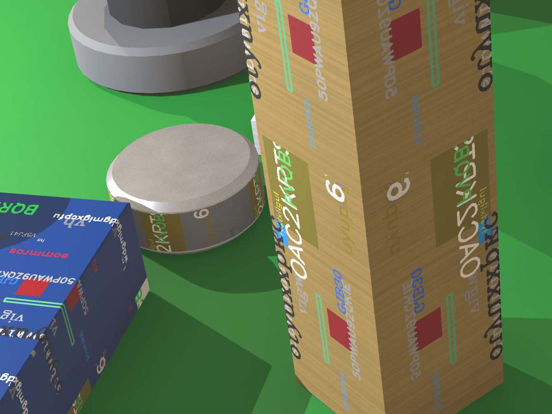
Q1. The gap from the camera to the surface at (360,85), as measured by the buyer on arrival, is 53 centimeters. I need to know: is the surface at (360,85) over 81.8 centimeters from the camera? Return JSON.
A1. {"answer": false}

